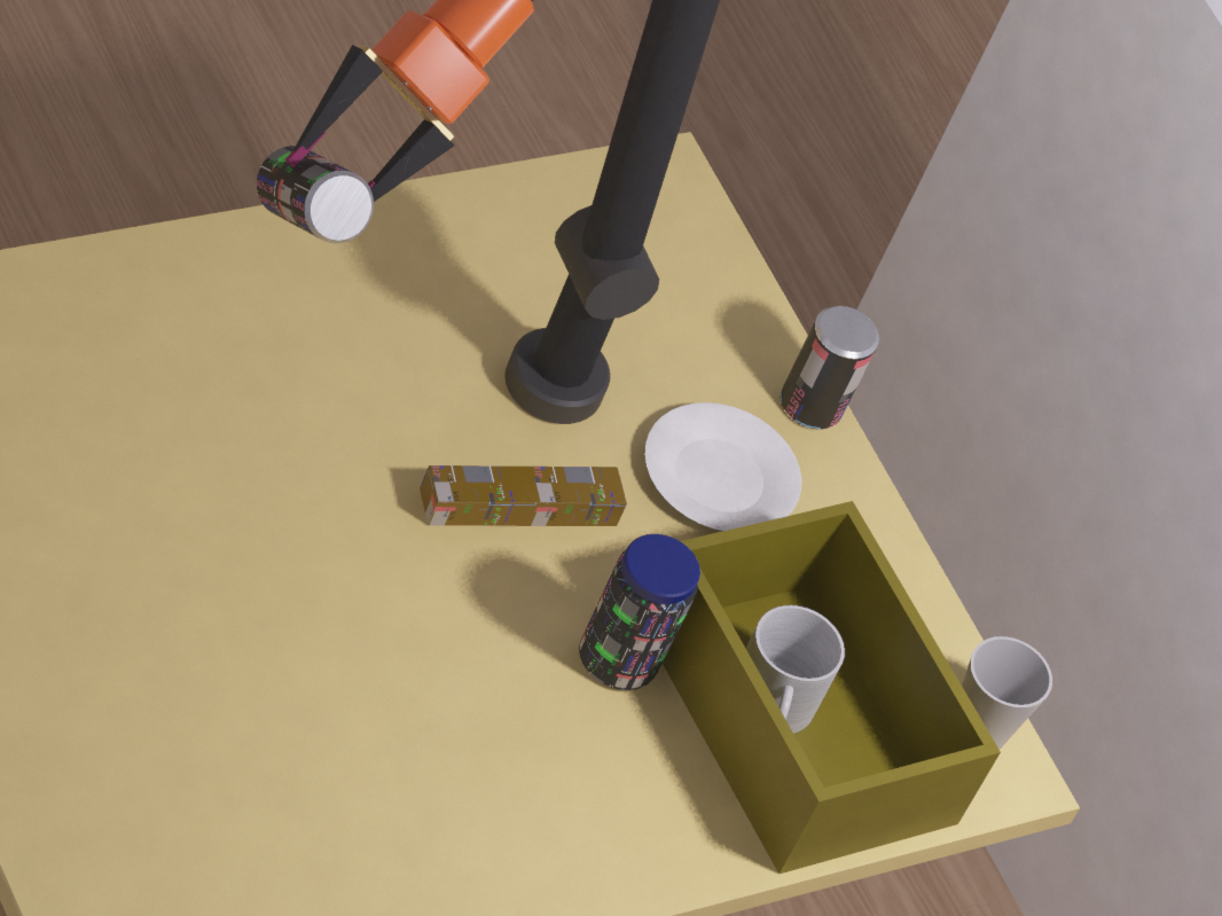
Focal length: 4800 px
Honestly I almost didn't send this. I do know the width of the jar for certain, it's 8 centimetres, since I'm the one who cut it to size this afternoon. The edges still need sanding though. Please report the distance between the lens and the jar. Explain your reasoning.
Actual span = 8.0 cm (from the question)
Edge pixels: (602, 593), (678, 630)
Span in the image = √((678 − 602)² + (630 − 593)²) = 85 px
Distance = focal length × actual span ÷ span in the image = 4800 × 8.0 ÷ 85 = 451.8 cm
